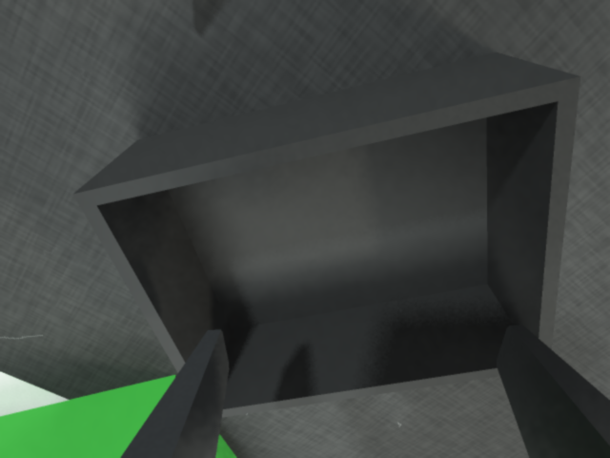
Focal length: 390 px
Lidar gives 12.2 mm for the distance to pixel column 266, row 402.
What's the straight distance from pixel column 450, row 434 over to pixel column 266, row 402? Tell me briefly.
I get 11.9 centimeters.
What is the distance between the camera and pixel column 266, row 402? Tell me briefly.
It looks closer to 12.2 centimeters, so I'd double-check that 12.2 mm.
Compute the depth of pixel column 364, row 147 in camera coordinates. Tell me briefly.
Estimated at 11.7 centimeters.
